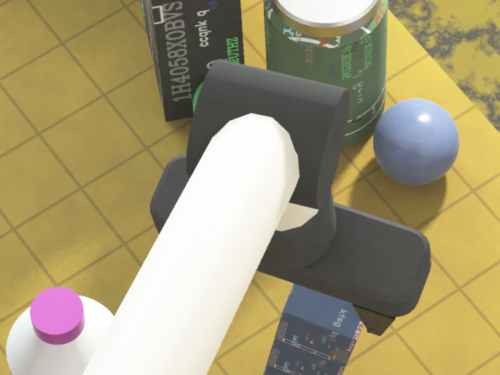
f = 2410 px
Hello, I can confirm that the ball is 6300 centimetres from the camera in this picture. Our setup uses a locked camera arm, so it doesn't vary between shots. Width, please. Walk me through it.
6300 centimetres can't be right, so I'll go by the picture.
Depth ~ 154.8 cm
Endpoints: (373, 142), (458, 142)
Apparent size = 458 - 373 = 85 px
Physical size = depth * apparent size / focal length = 154.8 * 85 / 2410 = 5.5 cm
